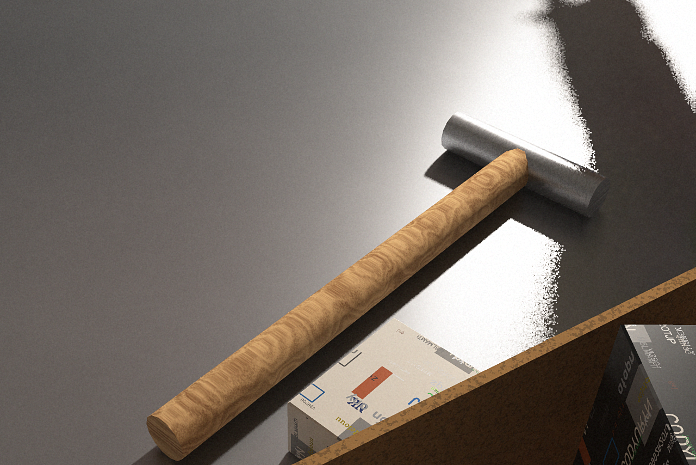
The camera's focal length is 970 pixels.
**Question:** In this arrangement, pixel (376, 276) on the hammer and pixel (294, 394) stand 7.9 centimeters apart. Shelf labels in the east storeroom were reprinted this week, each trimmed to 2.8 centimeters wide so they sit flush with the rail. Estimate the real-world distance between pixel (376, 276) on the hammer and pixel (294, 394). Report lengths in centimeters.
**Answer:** 7.9 centimeters.

